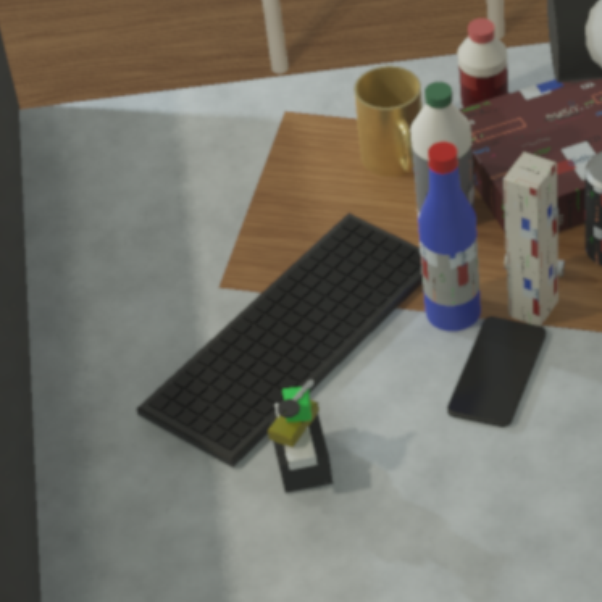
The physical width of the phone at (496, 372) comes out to 0.2 ft.
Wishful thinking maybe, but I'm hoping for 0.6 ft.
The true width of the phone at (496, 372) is 0.2 ft.
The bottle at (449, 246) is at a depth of 7.6 ft.
